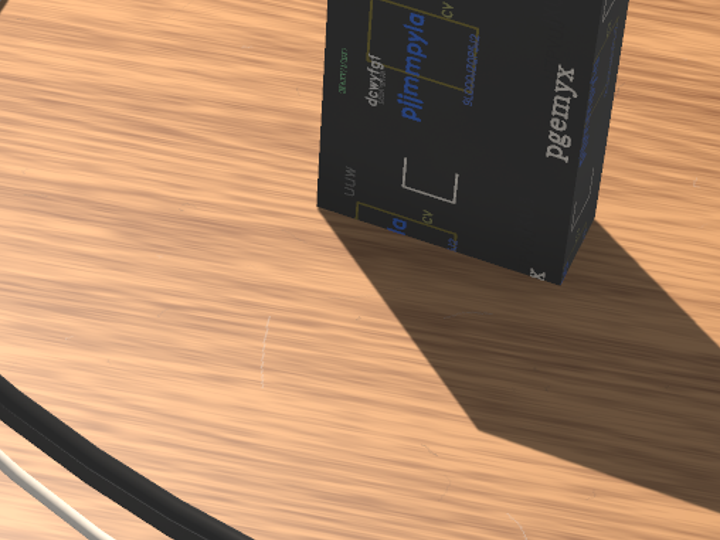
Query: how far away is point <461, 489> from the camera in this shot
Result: 0.886 m
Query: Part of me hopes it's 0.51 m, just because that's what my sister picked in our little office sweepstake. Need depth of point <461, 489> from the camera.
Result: 0.886 m
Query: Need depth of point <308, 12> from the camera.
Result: 1.046 m
